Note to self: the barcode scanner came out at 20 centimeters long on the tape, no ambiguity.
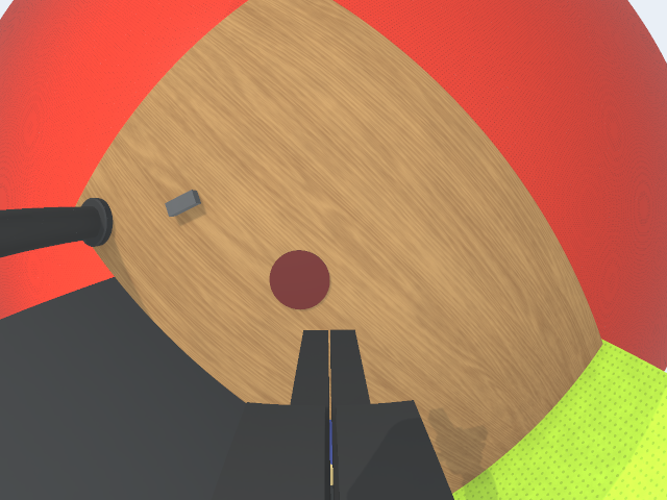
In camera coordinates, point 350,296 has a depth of 42.3 centimeters.
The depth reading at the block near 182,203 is 37.5 centimeters.
